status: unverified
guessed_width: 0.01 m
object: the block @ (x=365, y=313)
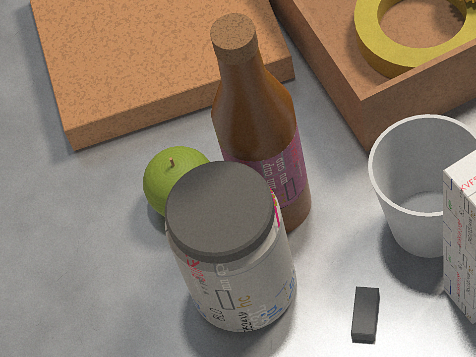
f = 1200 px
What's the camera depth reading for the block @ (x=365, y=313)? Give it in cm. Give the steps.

Actual size ~ 1.8 cm
Edge pixels: (353, 312), (377, 314)
Size in pixels = sqrt((377 - 353)**2 + (314 - 312)**2) = 24 px
Distance from the camera = focal length * actual size / size in pixels = 1200 * 1.8 / 24 = 90.0 cm
